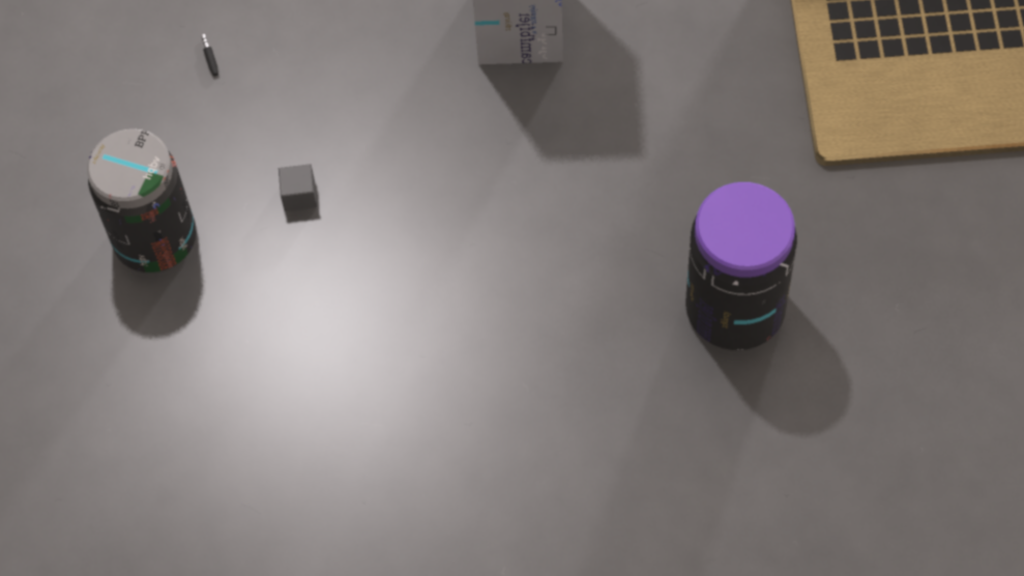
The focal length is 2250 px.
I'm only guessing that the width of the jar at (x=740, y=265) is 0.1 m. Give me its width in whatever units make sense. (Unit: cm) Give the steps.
Depth ≈ 156.5 cm
Opposite edges: (689, 261), (791, 271)
Apparent size = √((791 - 689)² + (271 - 261)²) = 102 px
True size = depth · apparent size / focal length = 156.5 · 102 / 2250 = 7.1 cm
